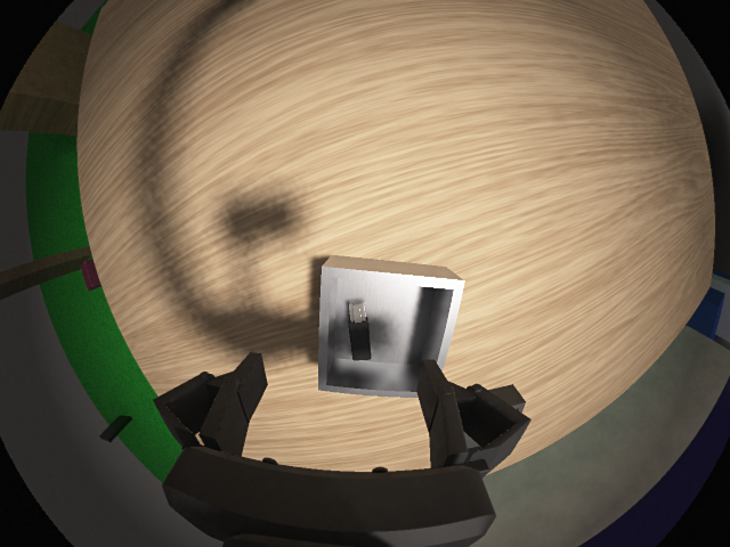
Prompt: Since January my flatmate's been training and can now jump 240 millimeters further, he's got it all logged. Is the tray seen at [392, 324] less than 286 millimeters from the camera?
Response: yes

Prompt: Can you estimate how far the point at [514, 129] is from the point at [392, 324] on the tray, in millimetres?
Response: 199

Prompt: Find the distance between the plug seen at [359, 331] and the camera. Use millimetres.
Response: 189

